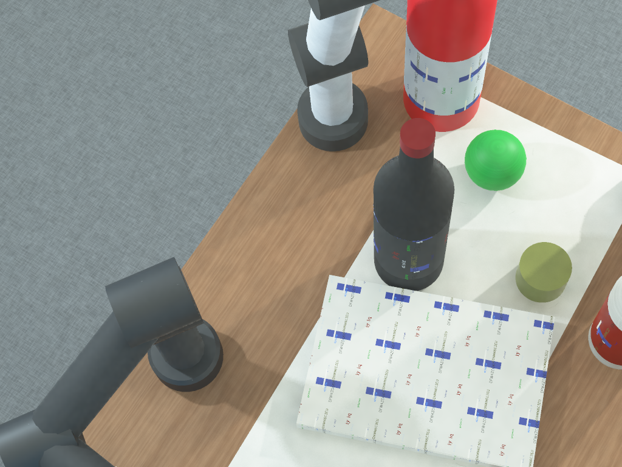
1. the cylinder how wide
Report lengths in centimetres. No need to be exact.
5
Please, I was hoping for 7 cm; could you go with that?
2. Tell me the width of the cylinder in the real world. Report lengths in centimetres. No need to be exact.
5
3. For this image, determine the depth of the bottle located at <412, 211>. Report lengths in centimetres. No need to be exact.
105
